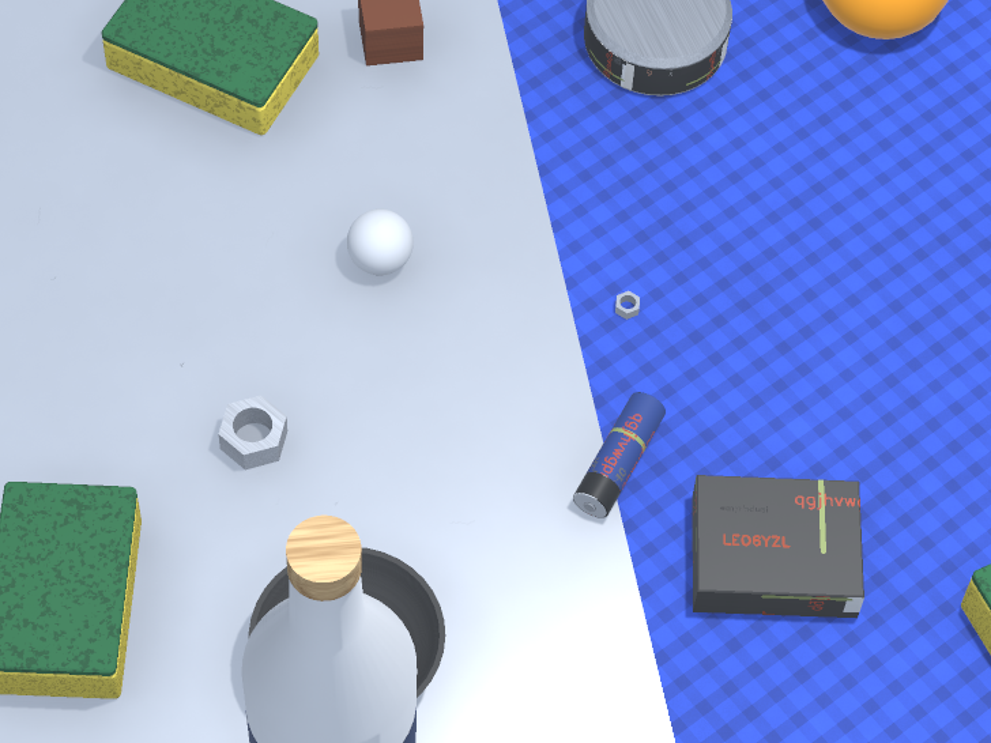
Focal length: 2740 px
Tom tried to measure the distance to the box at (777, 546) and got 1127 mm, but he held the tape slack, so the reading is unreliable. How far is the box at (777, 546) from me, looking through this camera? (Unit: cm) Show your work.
Physical span ≈ 8.7 cm
Endpoints: (693, 543), (860, 549)
Span in the image = √((860 − 693)² + (549 − 543)²) = 167 px
Depth = focal length × physical span ÷ span in the image = 2740 × 8.7 ÷ 167 = 142.7 cm
